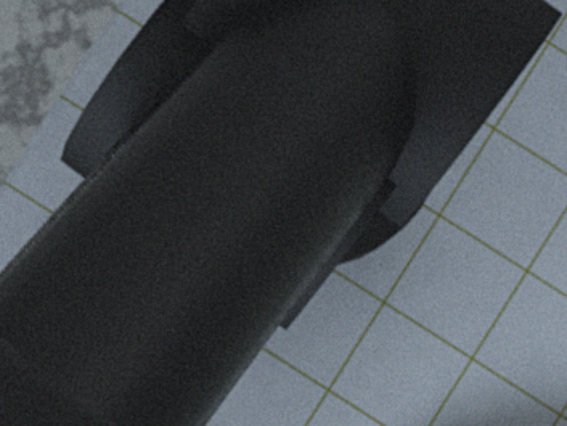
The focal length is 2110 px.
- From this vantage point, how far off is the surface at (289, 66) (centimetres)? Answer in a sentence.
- I'd say 37.2cm.
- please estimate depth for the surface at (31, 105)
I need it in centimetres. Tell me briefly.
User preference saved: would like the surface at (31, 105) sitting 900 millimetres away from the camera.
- Estimated at 126.4cm.
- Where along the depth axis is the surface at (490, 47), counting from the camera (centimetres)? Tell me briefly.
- Approximately 39.5cm.
